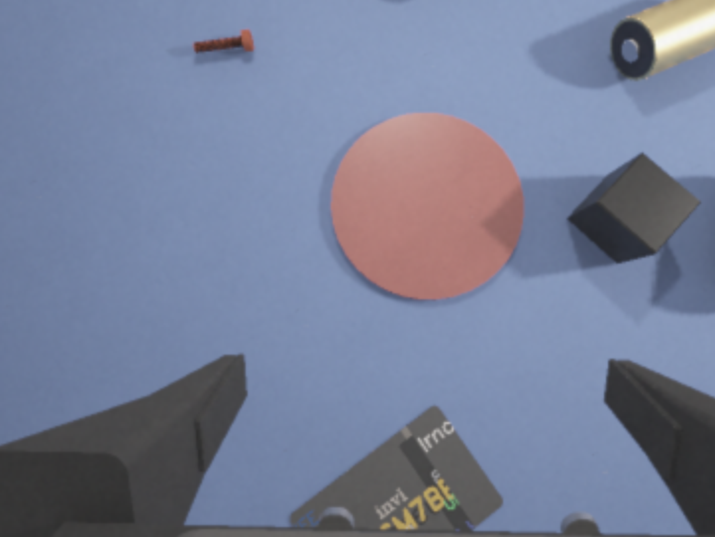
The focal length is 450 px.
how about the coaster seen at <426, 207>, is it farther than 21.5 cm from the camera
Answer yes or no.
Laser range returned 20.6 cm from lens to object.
no
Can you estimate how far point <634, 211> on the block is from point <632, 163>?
2 cm
